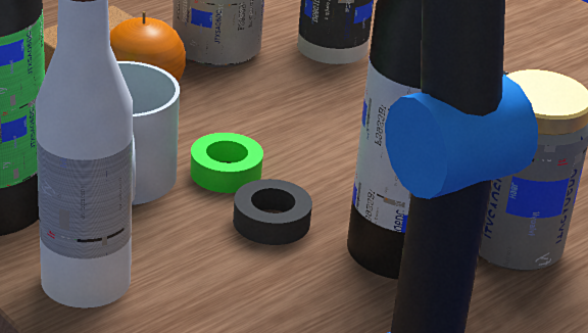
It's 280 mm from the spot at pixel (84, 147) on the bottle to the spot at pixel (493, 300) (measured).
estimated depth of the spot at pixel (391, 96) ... 810 mm
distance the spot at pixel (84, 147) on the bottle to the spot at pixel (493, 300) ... 280 mm
